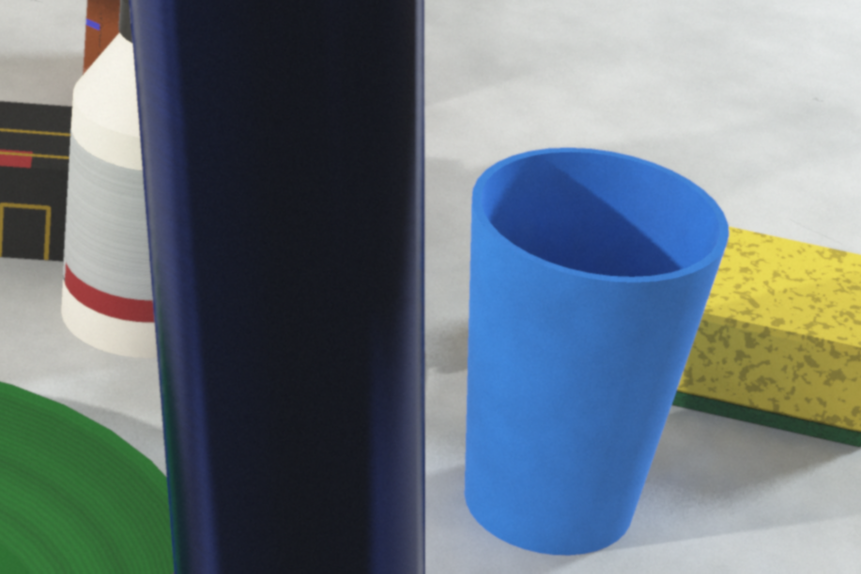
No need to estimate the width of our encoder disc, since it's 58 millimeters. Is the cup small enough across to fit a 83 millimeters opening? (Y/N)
Y.
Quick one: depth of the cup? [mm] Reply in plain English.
769 millimeters or so.
